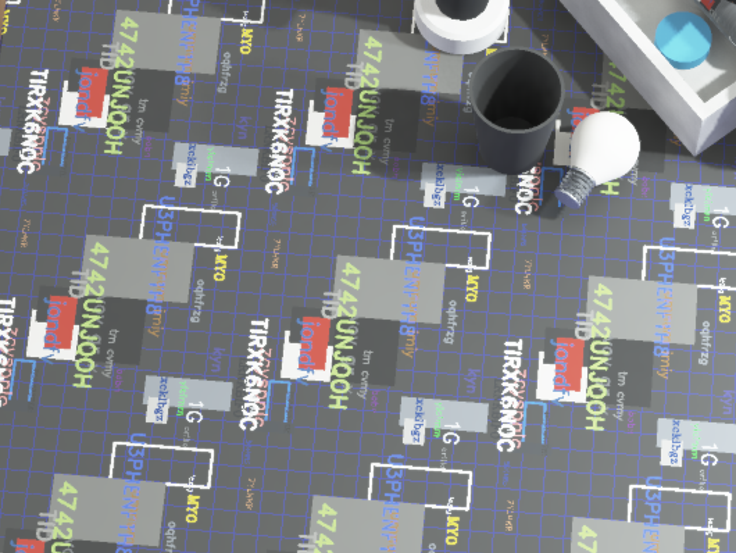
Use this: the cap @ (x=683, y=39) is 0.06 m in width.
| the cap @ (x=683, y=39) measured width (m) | 0.06 |
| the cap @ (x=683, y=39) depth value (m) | 3.52 |
